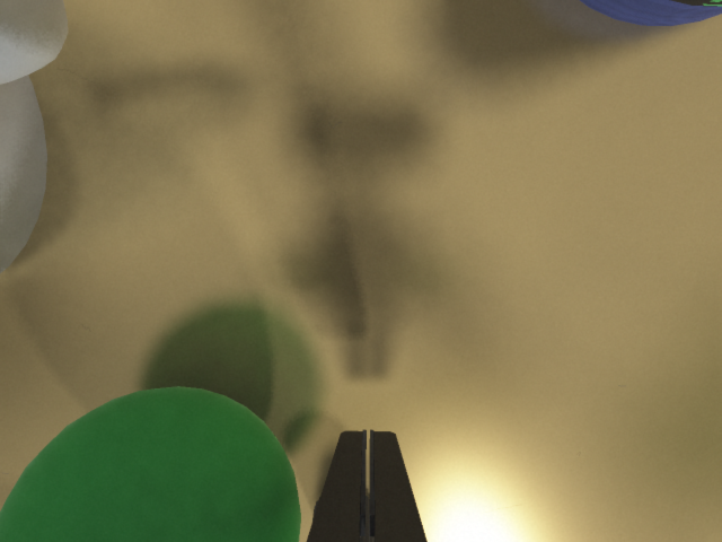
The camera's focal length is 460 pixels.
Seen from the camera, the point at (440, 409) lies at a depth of 119 millimetres.
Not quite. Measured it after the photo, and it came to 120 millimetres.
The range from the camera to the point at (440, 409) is 120 millimetres.
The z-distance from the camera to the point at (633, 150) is 102 millimetres.
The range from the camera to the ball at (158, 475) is 76 millimetres.
